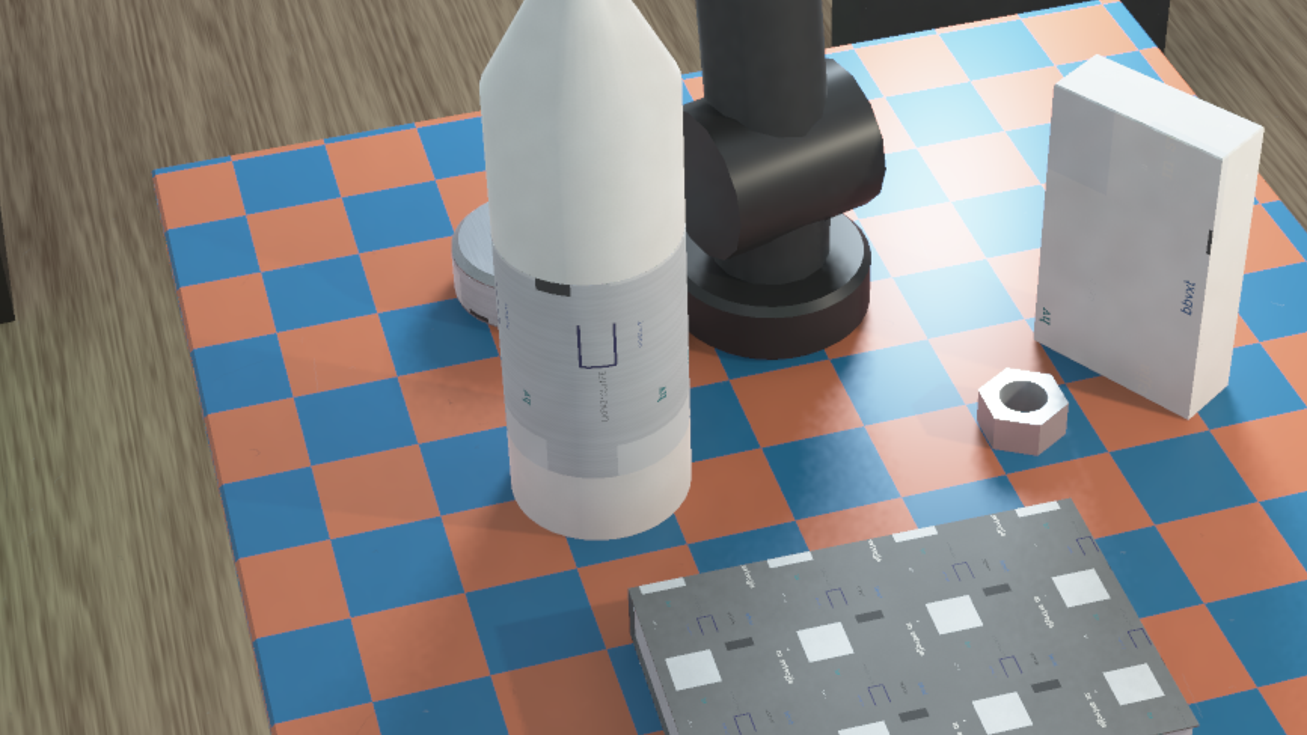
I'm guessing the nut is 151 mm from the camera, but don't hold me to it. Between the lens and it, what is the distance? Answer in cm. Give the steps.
Real size ≈ 4.3 cm
Edges: (978, 405), (1066, 418)
Size in the image = sqrt((1066 - 978)^2 + (418 - 405)^2) = 89 px
Focal length ≈ 2580 px
Depth = focal length * real size / size in the image = 2580 * 4.3 / 89 = 124.7 cm
